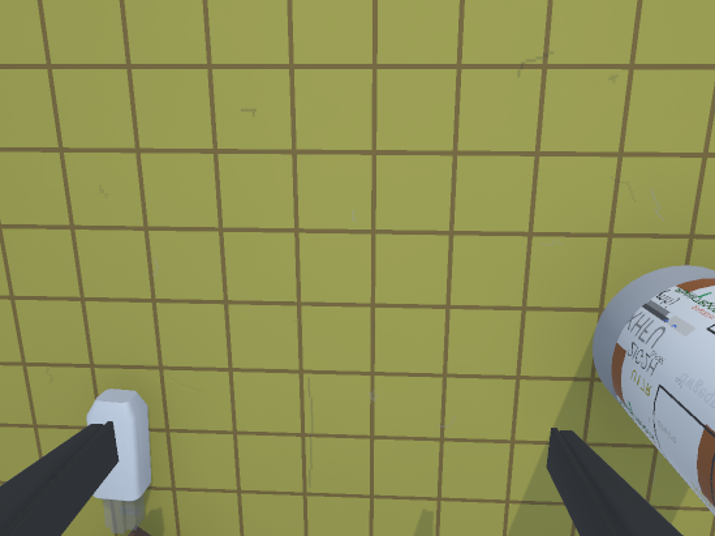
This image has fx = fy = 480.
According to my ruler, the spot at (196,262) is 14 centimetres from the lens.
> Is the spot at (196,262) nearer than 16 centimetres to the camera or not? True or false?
True
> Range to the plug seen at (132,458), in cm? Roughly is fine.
15 centimetres
